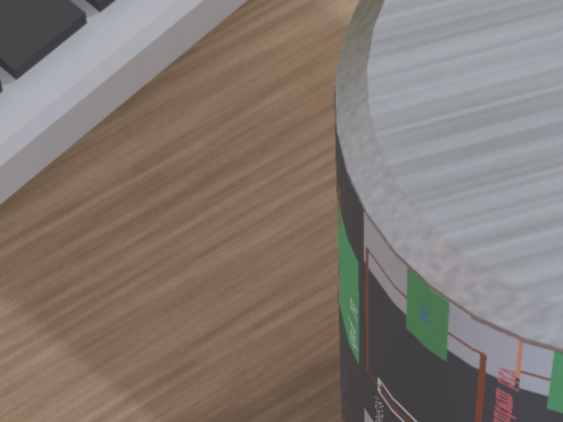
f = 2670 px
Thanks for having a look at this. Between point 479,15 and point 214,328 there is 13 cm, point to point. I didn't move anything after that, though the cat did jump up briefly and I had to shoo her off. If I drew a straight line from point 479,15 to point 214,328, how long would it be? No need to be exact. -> 13 cm, going by the figure you gave.
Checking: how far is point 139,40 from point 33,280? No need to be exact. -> I get 5 cm.
